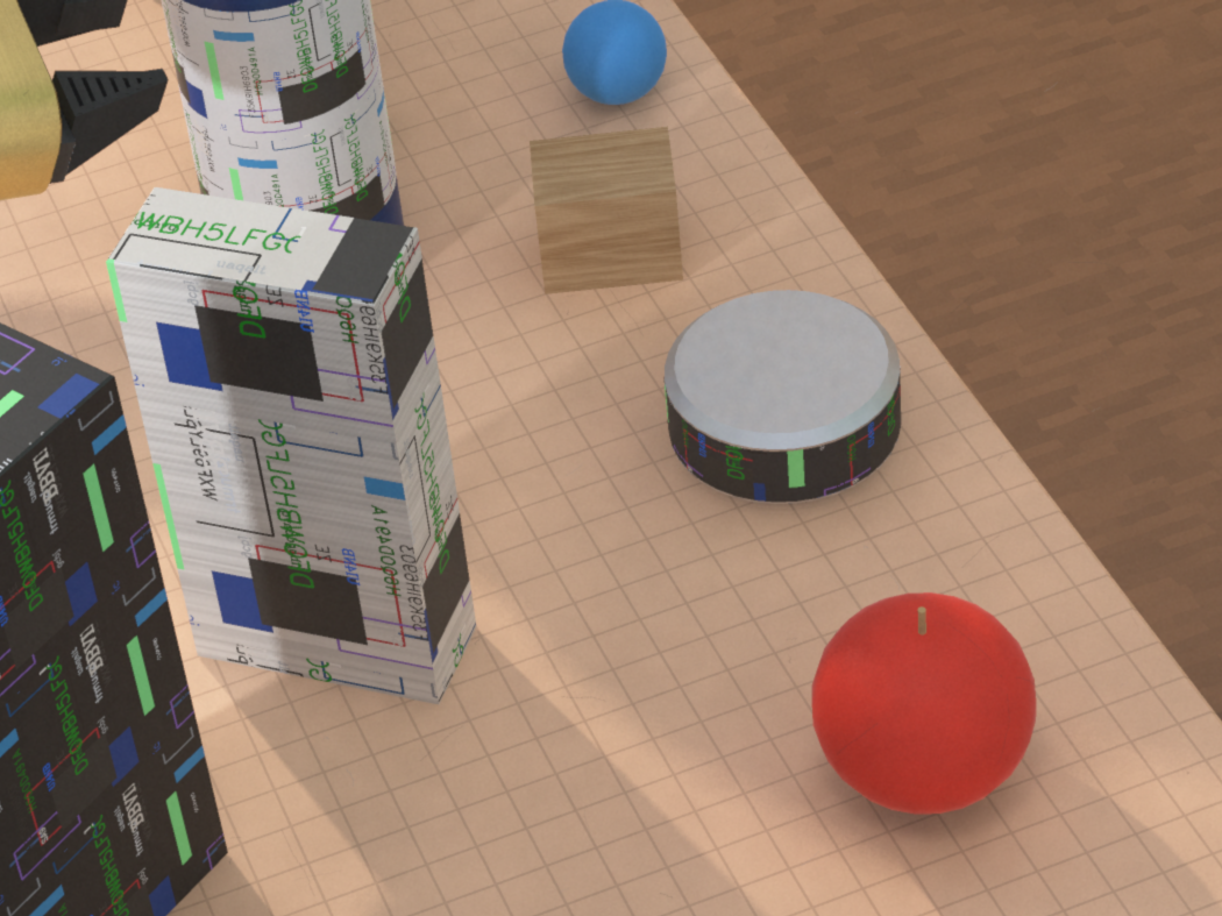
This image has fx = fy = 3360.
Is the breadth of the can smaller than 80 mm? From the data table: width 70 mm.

Yes

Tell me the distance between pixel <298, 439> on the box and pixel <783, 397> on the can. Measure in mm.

170 mm

